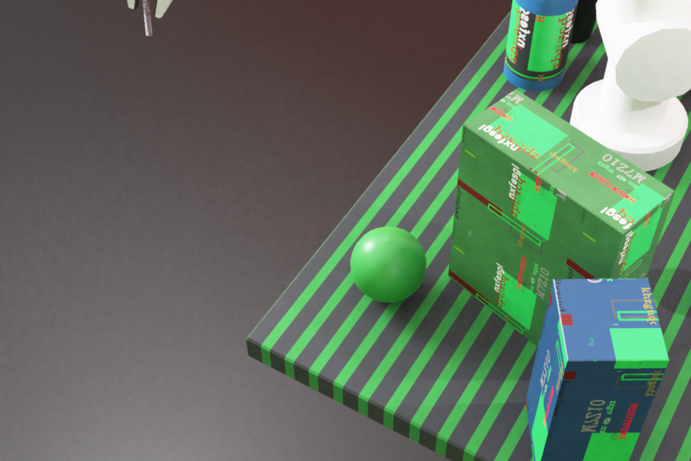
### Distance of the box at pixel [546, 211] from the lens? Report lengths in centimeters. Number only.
80.5

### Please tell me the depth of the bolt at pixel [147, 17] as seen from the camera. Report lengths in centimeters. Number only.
96.6

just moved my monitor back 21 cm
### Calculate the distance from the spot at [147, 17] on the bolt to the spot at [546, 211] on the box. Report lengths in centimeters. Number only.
42.6

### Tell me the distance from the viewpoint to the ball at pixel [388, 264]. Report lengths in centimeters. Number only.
90.7

